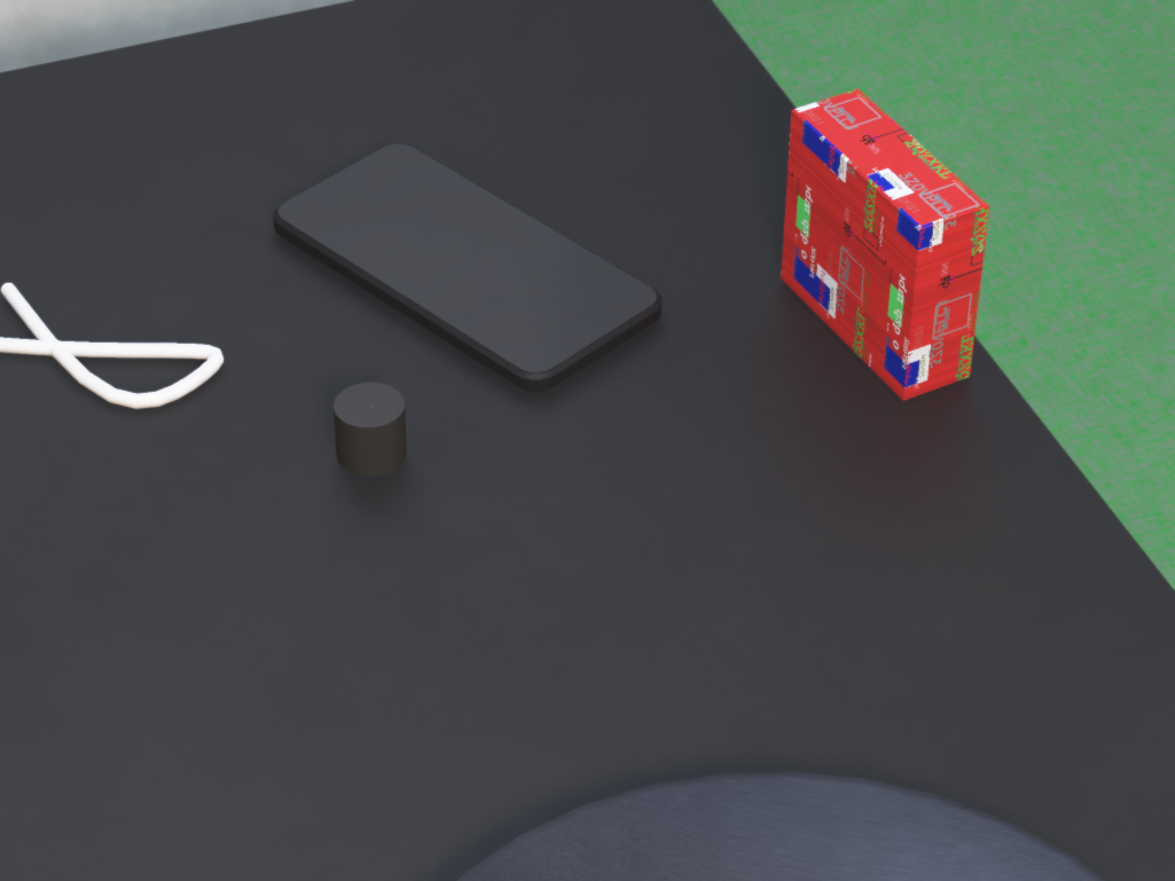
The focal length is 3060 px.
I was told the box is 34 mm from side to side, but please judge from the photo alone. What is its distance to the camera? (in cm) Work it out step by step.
Real span ≈ 9.2 cm
Opposite edges: (790, 147), (975, 331)
Apparent span = sqrt((975 - 790)^2 + (331 - 147)^2) = 261 px
Depth = focal length * real span / apparent span = 3060 * 9.2 / 261 = 107.9 cm
